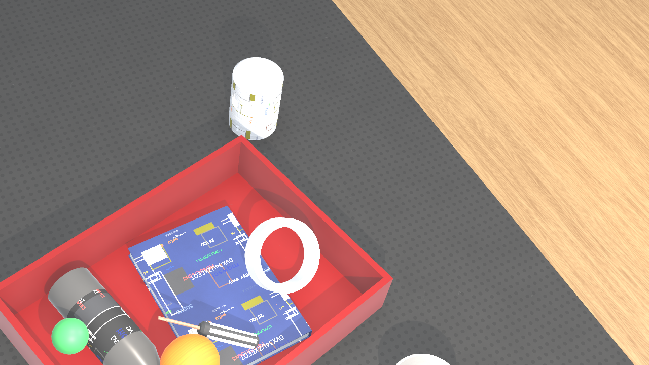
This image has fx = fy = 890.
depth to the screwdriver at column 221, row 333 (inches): 42
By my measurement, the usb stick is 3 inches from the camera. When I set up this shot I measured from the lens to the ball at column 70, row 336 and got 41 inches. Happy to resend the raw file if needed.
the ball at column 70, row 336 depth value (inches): 41
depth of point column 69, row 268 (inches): 45
